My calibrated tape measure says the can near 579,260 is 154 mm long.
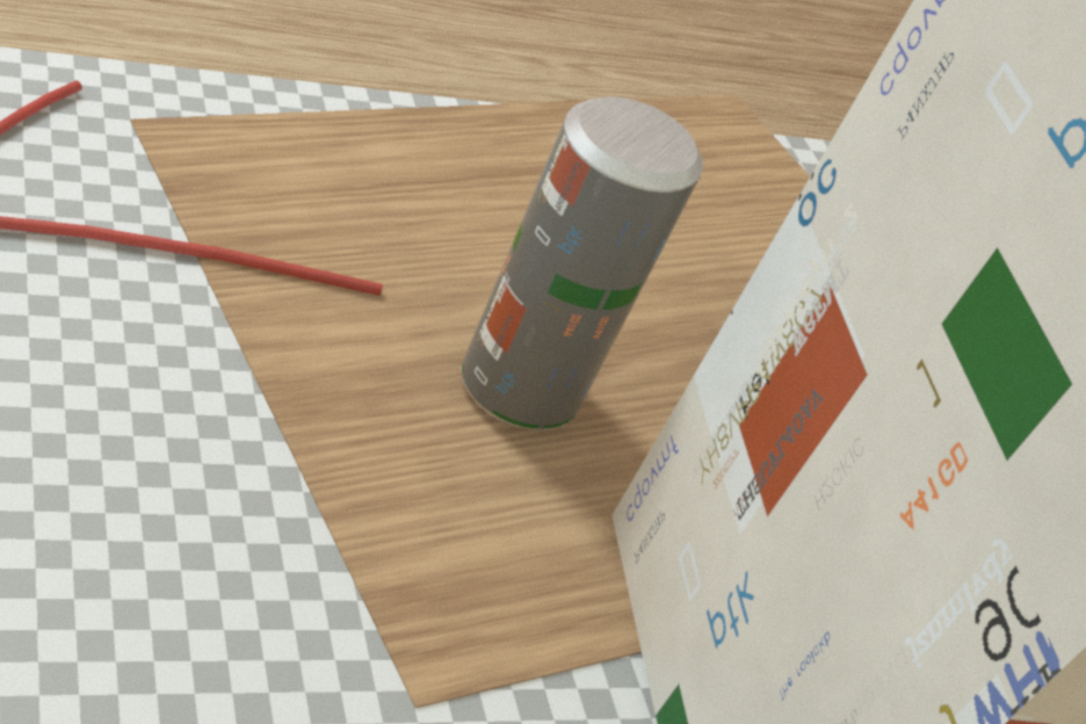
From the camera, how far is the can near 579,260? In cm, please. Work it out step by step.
Real size ≈ 15.4 cm (your figure)
Endpoints: (497, 418), (653, 106)
Size in pixels = √((653 - 497)² + (418 - 106)²) = 349 px
Focal length ≈ 1440 px
Depth = focal length · real size / size in pixels = 1440 · 15.4 / 349 = 63.5 cm
